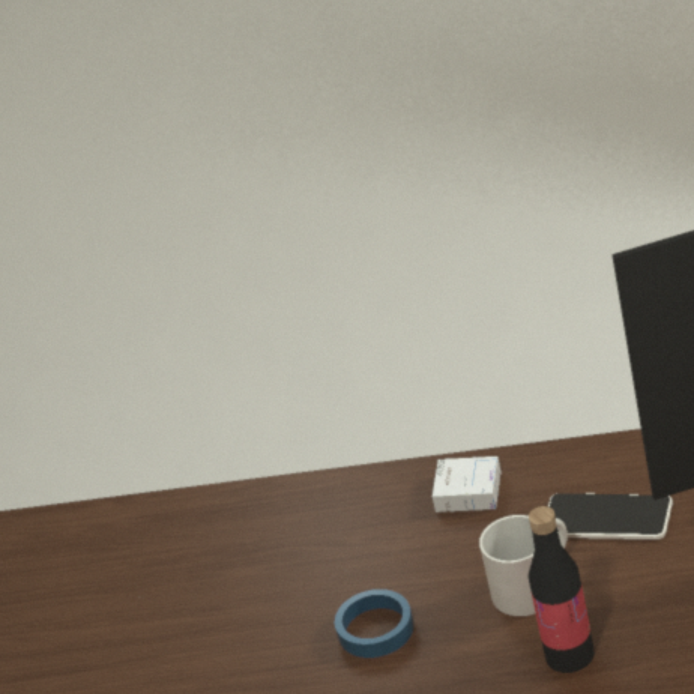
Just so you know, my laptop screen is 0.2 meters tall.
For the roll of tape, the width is 0.09 meters.
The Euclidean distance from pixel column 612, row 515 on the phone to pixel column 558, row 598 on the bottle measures 0.29 meters.
